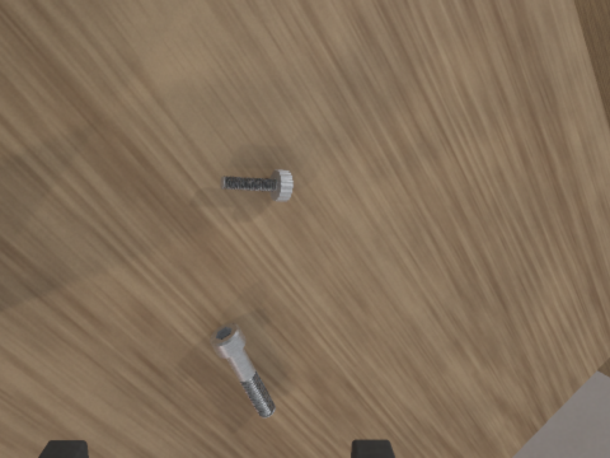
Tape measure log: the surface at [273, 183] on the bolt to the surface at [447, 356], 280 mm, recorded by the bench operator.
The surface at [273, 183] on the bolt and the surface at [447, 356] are 280 mm apart.
